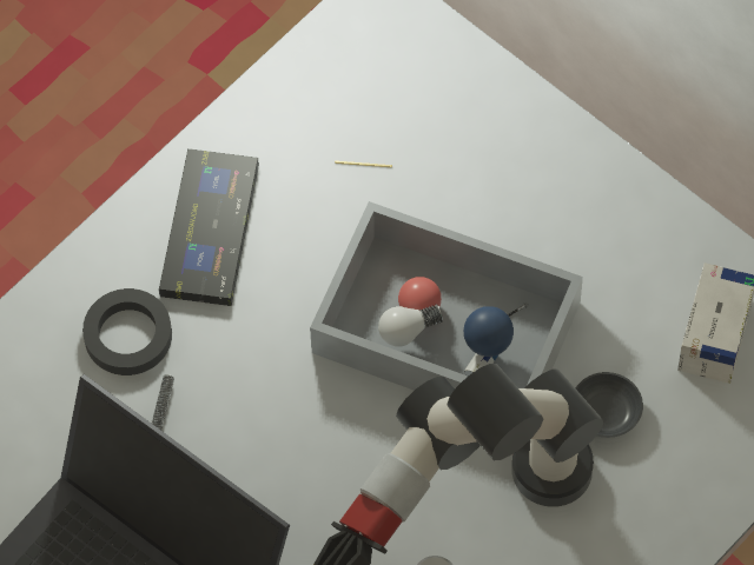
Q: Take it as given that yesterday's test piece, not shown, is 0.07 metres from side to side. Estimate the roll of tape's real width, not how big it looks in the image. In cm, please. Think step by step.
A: Depth ≈ 418.7 cm
Edges: (83, 331), (171, 331)
Size in pixels = 171 − 83 = 88 px
Focal length ≈ 3200 px
Physical size = depth × size in pixels / focal length = 418.7 × 88 / 3200 = 11.5 cm
